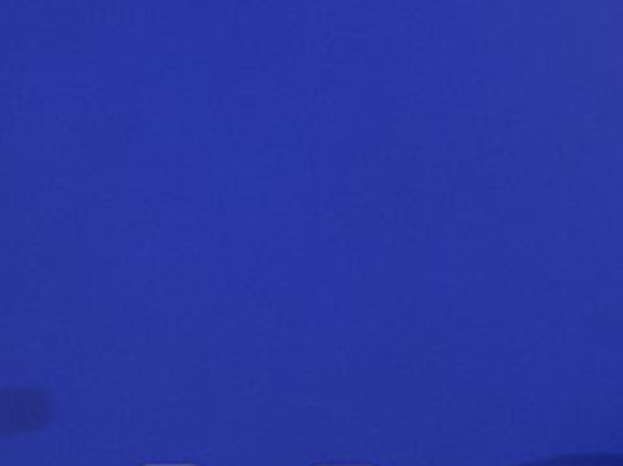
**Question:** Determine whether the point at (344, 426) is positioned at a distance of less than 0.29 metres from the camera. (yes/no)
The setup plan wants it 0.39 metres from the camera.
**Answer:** Yes.

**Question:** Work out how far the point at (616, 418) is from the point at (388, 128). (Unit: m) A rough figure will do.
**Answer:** Going straight from the point at (616, 418) to the point at (388, 128) covers 0.08 metres.

